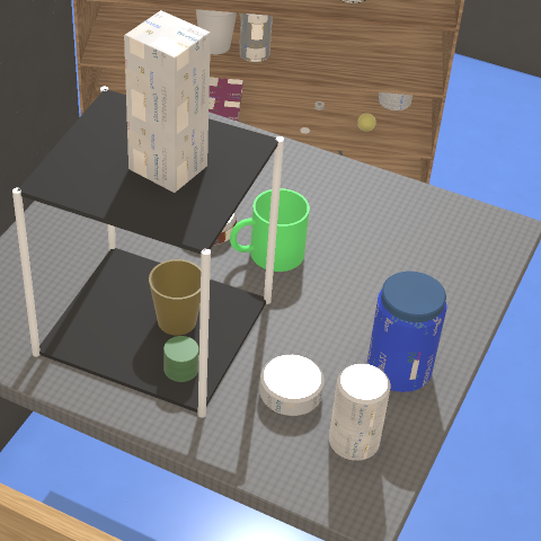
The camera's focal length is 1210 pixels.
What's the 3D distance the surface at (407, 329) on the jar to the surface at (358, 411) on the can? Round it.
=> ~14 cm.
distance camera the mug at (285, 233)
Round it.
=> ~176 cm.
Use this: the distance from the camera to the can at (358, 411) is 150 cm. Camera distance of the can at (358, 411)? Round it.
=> 150 cm.
